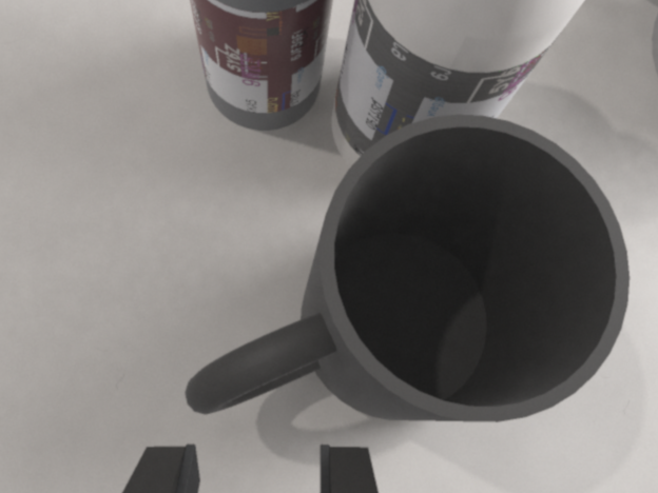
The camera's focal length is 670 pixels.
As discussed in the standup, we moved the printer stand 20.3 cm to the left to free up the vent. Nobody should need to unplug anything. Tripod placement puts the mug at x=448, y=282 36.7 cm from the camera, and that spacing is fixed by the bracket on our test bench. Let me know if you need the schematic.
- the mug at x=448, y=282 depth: 36.7 cm
